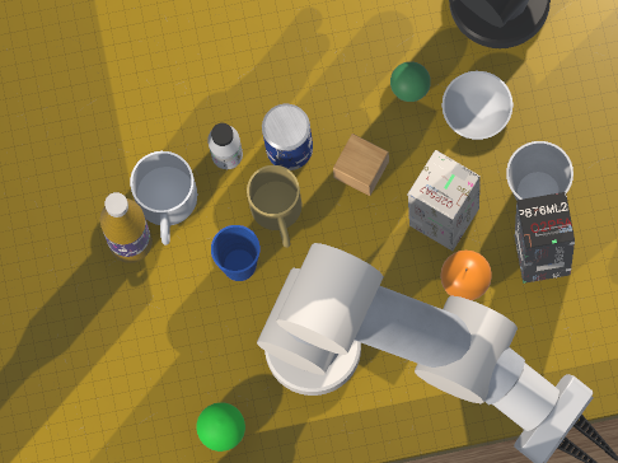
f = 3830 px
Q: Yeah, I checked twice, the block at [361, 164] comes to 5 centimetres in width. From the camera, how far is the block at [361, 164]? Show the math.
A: Physical size = 5.0 cm (as stated)
Opposite edges: (341, 154), (381, 175)
Size in the image = √((381 - 341)² + (175 - 154)²) = 45 px
Depth = focal length · physical size / size in the image = 3830 · 5.0 / 45 = 425.6 cm
